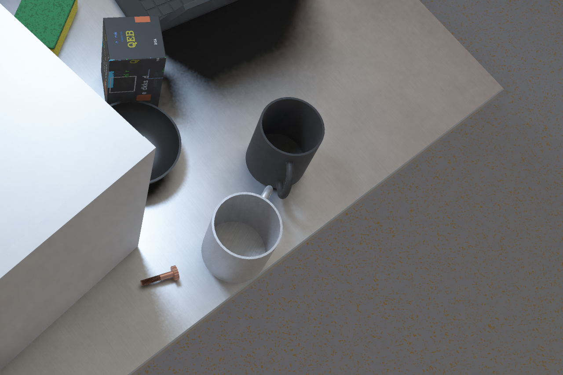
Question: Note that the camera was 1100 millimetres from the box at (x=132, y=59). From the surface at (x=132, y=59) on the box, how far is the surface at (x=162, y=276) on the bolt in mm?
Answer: Approximately 295 millimetres.

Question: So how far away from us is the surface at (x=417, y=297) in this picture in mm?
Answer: Approximately 2252 millimetres.

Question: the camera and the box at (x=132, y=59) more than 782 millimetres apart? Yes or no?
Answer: Yes.

